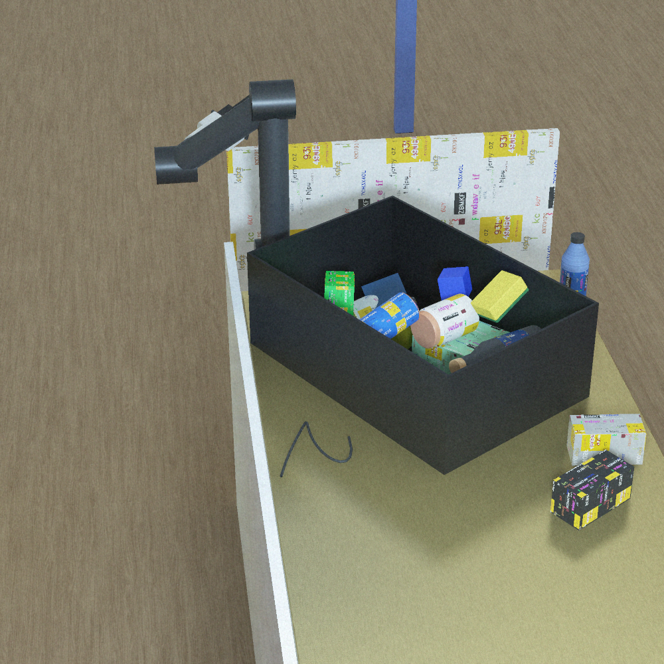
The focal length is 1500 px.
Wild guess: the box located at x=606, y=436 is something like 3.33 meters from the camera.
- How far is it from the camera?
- about 2.79 meters
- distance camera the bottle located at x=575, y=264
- about 3.21 meters
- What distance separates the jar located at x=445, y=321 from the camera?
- about 2.96 meters
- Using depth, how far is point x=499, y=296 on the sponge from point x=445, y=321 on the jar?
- about 0.12 meters
